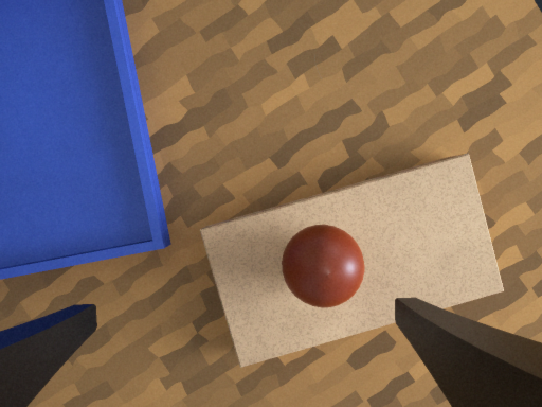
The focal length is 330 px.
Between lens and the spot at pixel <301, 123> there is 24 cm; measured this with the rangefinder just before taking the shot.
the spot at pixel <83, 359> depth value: 24.4 cm
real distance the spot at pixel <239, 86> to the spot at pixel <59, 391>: 26 cm
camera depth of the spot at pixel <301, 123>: 24 cm
